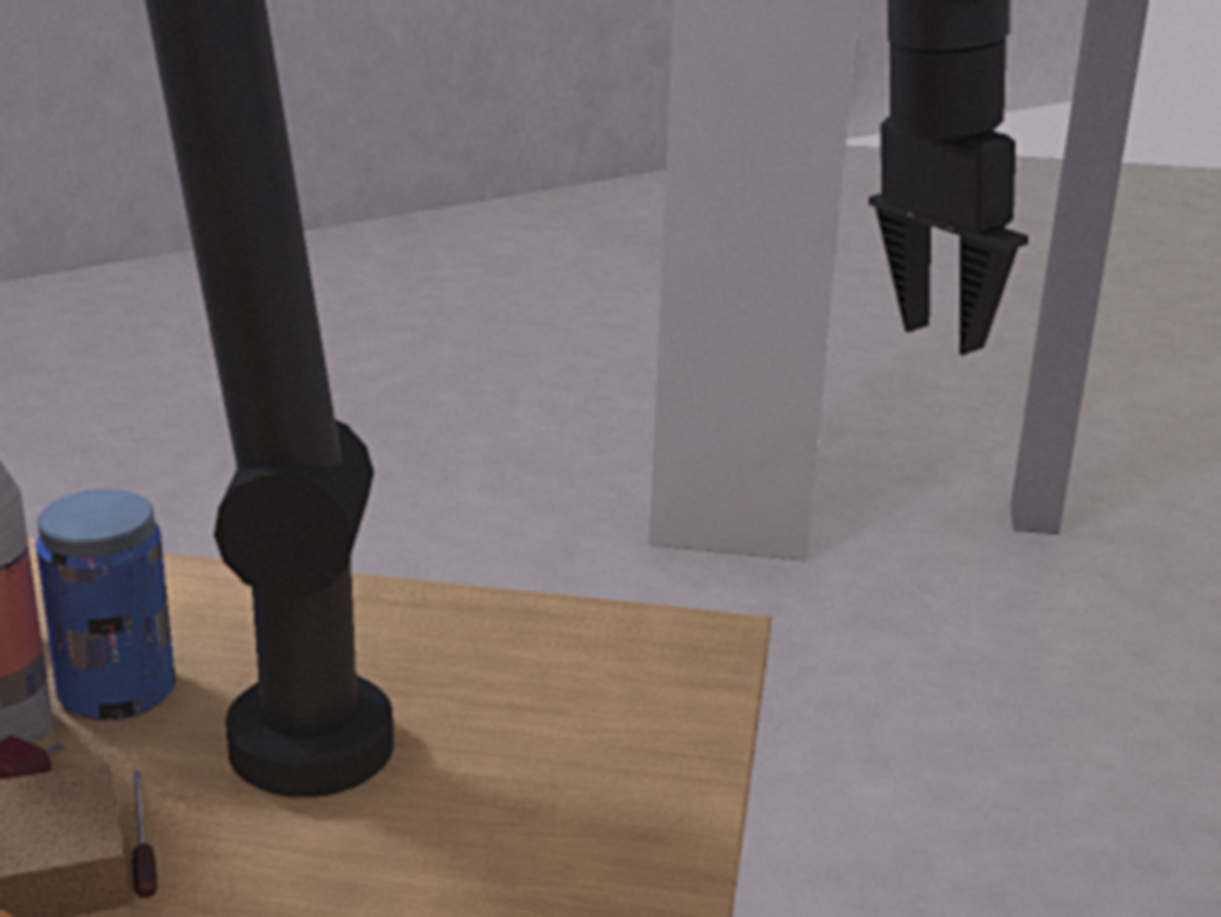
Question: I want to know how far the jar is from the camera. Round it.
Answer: approx. 48 in

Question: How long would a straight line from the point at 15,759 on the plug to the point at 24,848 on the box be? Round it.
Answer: approx. 5 in

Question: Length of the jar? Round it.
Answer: approx. 6 in

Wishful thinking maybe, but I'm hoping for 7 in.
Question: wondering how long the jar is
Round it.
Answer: approx. 6 in

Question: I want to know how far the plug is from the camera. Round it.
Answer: approx. 47 in

